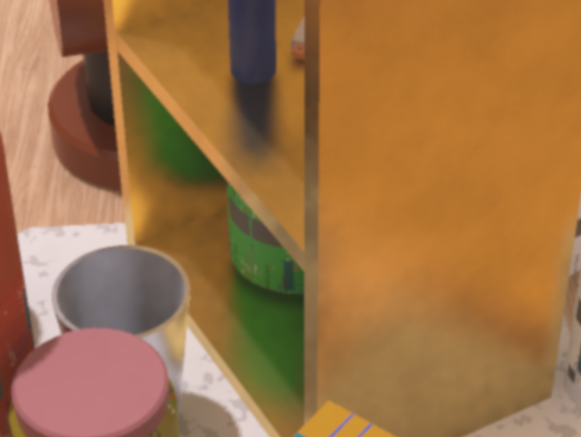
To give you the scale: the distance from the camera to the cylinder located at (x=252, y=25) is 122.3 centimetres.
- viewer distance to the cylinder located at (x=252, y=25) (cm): 122.3
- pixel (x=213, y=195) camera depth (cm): 147
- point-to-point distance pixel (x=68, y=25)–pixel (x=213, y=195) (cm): 19.4
